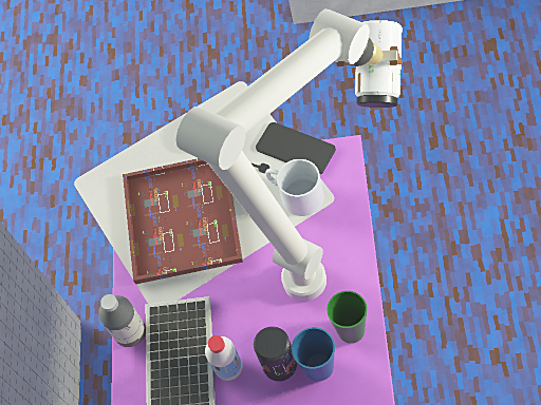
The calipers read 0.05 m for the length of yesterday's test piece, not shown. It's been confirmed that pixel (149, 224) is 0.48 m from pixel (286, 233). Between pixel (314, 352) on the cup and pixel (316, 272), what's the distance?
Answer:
Approximately 0.16 m.
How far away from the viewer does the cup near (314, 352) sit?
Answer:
Approximately 1.98 m.
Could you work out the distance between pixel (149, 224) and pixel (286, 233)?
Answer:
0.48 m.
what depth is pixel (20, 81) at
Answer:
Approximately 3.47 m.
